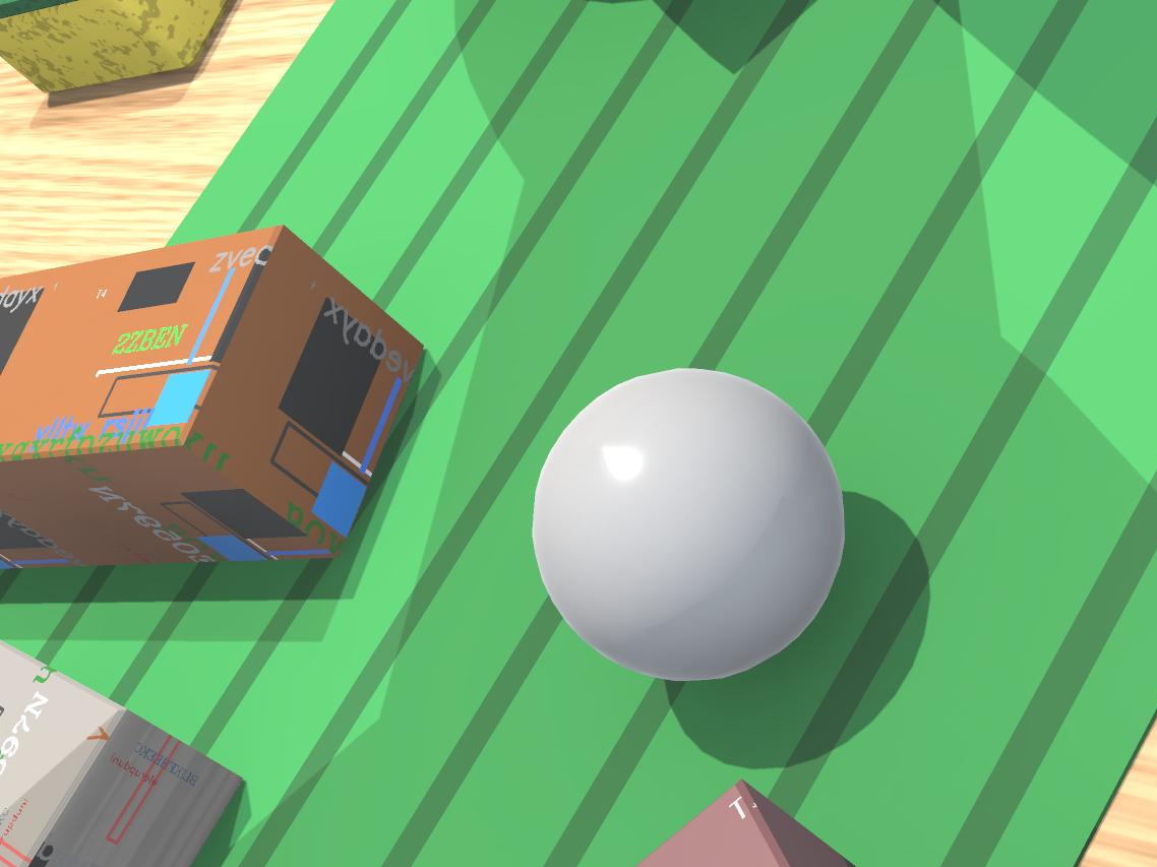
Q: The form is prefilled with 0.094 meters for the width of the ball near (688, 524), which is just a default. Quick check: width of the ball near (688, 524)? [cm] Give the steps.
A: Distance from the camera ≈ 27.3 cm
Endpoints: (578, 414), (798, 634)
Size in the image = √((798 - 578)² + (634 - 414)²) = 311 px
Focal length ≈ 2050 px
Physical size = distance from the camera × size in the image / focal length = 27.3 × 311 / 2050 = 4.1 cm
